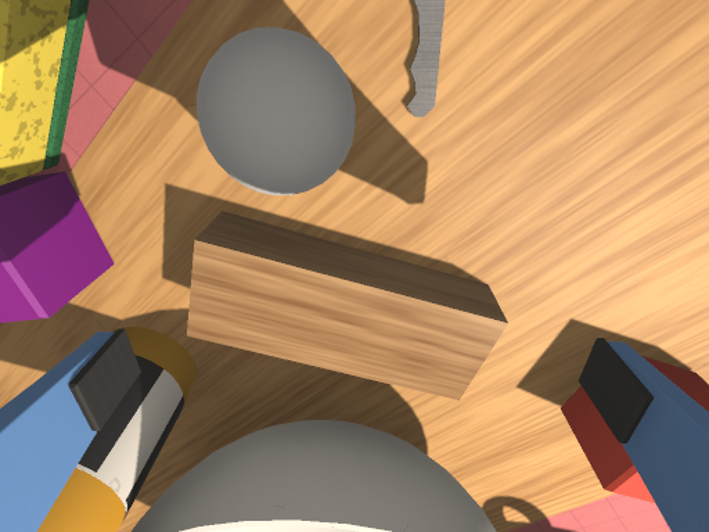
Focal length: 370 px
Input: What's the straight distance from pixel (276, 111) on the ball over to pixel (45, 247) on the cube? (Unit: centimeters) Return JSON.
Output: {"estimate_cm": 9.2}
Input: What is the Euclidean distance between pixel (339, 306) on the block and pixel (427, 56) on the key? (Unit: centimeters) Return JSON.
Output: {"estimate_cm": 7.8}
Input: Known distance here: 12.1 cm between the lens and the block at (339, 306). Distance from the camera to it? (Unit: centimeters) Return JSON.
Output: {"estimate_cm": 12.1}
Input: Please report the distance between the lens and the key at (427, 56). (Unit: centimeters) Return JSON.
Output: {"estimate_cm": 10.3}
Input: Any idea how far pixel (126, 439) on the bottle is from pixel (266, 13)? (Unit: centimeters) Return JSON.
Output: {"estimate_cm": 14}
